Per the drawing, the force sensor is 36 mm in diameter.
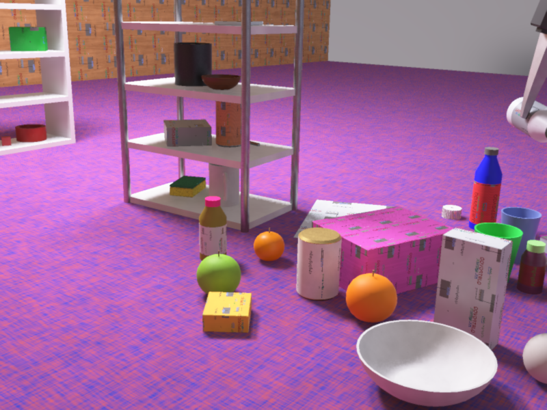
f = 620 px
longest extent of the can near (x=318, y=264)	124 mm
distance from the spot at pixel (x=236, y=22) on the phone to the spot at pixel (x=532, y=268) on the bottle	767 mm
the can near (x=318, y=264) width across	71 mm
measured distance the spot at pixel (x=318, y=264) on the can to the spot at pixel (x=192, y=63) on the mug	649 mm
